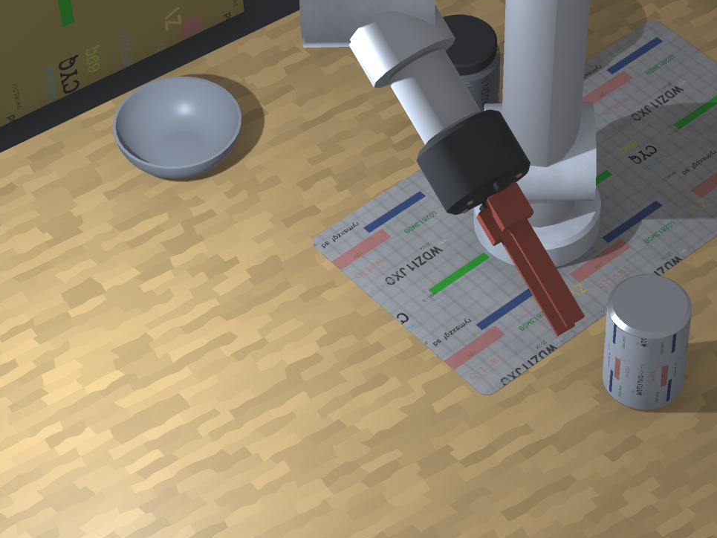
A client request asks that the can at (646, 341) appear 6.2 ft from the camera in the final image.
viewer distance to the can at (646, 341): 6.8 ft
